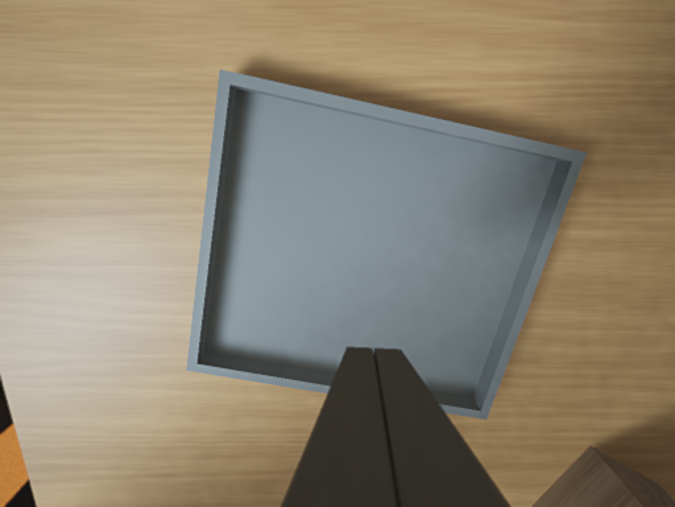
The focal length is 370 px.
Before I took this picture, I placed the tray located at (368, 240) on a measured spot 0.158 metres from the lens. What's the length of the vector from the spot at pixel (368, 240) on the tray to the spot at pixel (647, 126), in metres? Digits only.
0.123

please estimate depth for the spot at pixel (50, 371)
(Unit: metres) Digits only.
0.175

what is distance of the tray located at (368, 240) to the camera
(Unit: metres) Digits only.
0.158

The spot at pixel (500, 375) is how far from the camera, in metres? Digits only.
0.166

